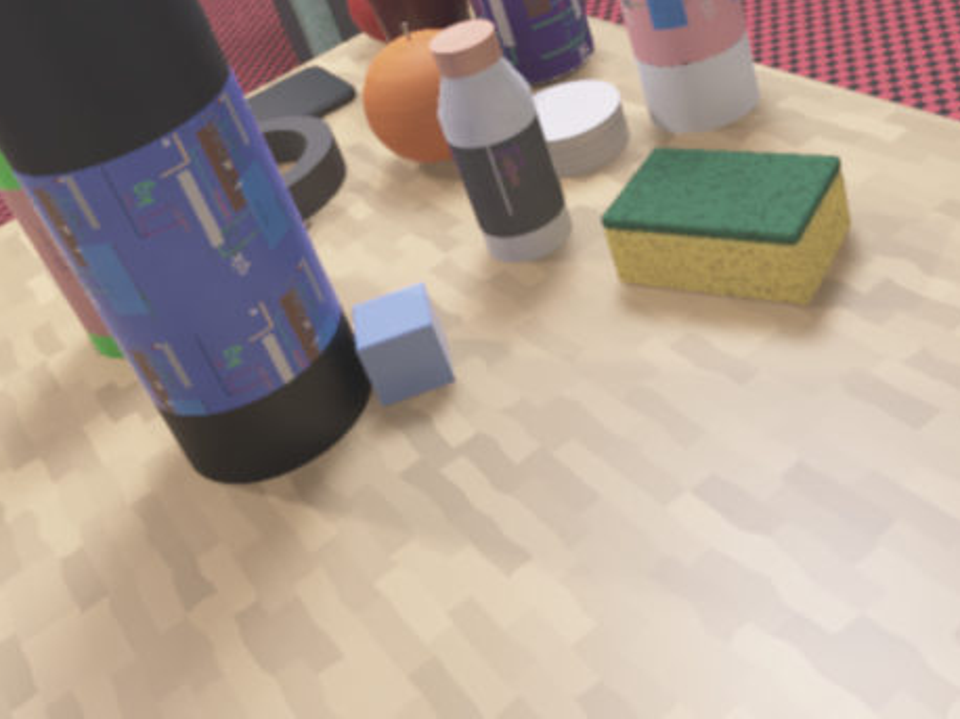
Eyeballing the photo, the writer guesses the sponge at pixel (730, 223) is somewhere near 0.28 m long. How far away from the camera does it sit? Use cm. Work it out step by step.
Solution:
Actual size ≈ 10.4 cm
Edge pixels: (600, 219), (847, 230)
Size in pixels = √((847 − 600)² + (230 − 219)²) = 247 px
Focal length ≈ 1160 px
Depth = focal length × actual size / size in pixels = 1160 × 10.4 / 247 = 48.8 cm
